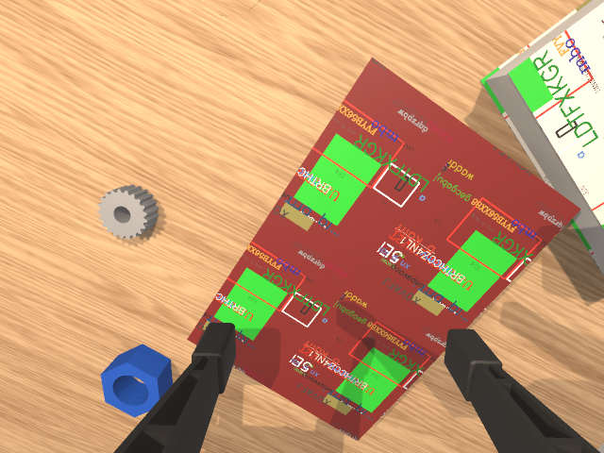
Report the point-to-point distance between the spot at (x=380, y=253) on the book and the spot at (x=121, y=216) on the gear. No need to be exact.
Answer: Close to 6 inches.
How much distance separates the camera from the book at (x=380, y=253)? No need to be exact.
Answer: 7 inches.
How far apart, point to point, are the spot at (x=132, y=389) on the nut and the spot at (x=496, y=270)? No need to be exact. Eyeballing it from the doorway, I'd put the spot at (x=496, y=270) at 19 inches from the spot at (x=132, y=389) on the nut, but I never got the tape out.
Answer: Somewhere around 10 inches.
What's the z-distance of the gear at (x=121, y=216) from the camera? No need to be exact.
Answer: It's 8 inches away.
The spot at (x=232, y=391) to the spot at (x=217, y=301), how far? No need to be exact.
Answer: Roughly 4 inches.
